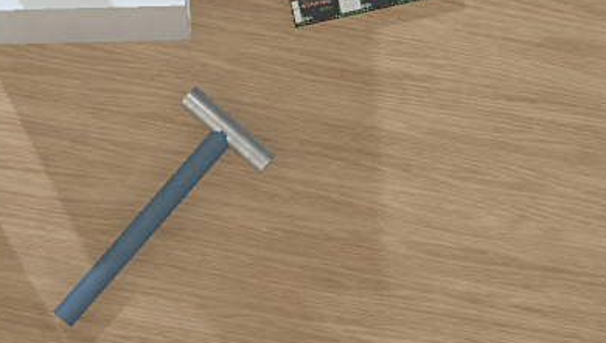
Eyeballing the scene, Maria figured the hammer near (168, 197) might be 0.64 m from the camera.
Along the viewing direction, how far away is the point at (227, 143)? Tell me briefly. Somewhere near 2.25 m.
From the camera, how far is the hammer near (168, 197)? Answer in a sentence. I'd estimate 2.23 m.
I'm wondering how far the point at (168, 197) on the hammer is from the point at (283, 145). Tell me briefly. roughly 0.14 m
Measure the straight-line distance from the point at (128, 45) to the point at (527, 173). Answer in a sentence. My estimate is 0.44 m.
